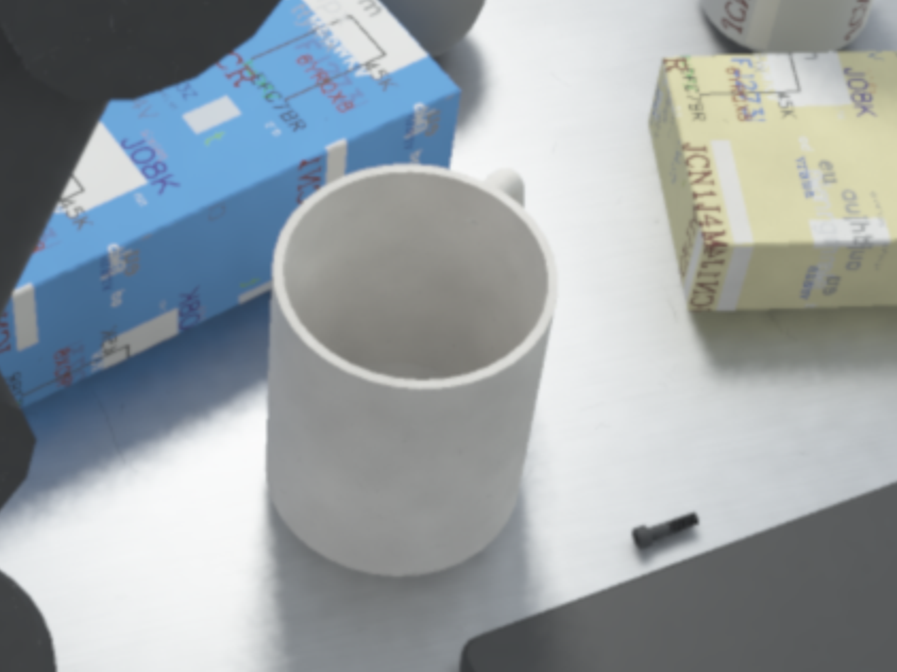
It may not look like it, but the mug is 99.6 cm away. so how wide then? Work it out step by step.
Depth = 99.6 cm (given)
Endpoints: (268, 364), (540, 376)
Span in pixels = sqrt((540 - 268)**2 + (376 - 364)**2) = 272 px
Focal length ~ 2390 px
True span = depth * span in pixels / focal length = 99.6 * 272 / 2390 = 11.3 cm
